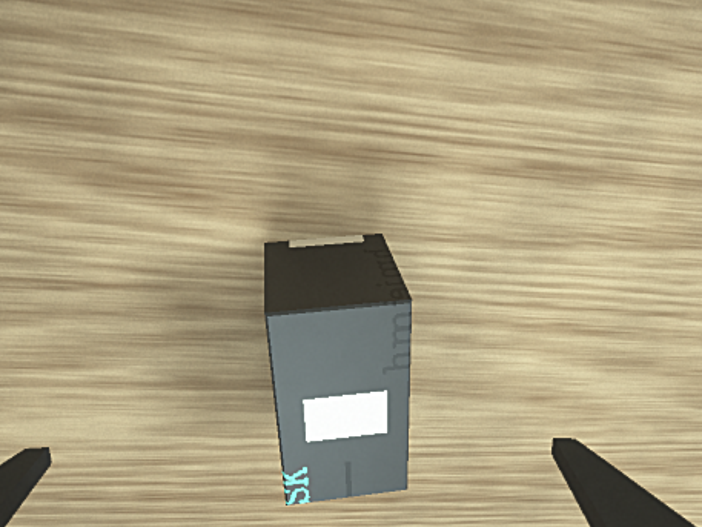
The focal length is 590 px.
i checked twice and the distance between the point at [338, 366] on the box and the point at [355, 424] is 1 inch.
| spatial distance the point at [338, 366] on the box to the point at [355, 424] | 1 inch |
